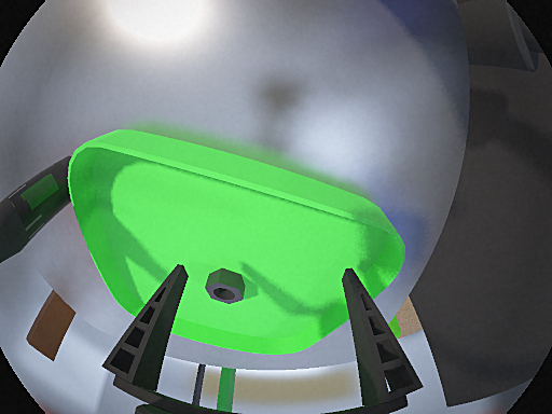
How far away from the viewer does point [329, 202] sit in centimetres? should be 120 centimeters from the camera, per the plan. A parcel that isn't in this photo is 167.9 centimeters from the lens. About 9.9 centimeters.
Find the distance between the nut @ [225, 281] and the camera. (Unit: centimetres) About 15.2 centimeters.
